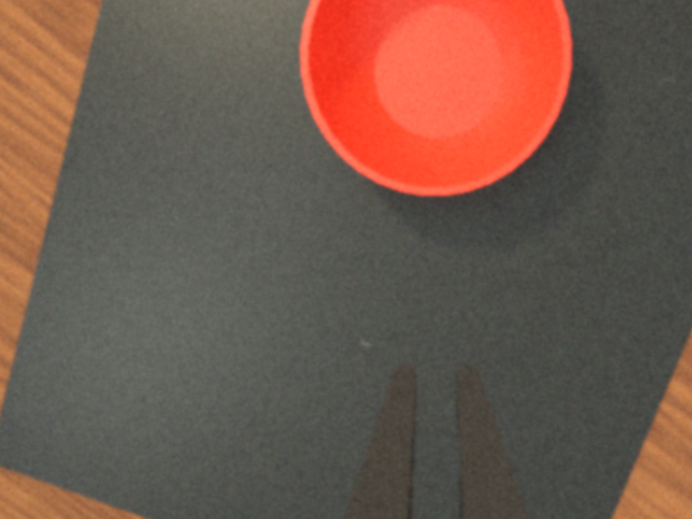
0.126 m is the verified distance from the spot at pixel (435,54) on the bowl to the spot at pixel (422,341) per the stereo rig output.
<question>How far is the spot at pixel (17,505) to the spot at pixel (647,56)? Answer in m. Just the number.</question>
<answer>0.366</answer>
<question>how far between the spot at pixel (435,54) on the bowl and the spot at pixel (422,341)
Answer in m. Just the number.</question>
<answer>0.126</answer>
